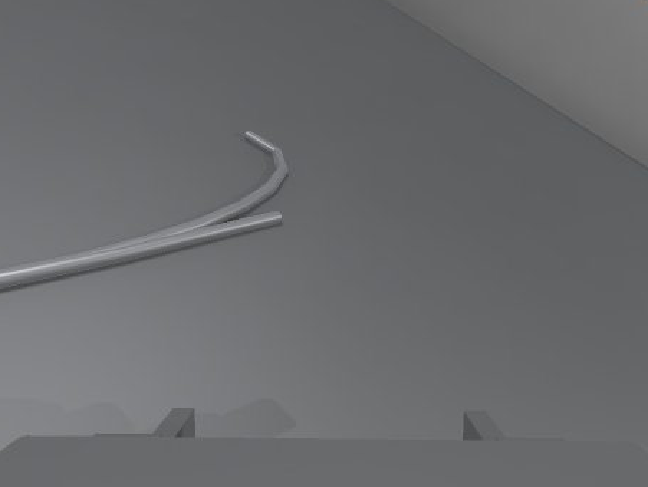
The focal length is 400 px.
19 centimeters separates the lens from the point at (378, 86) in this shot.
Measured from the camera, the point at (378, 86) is 19 centimeters away.
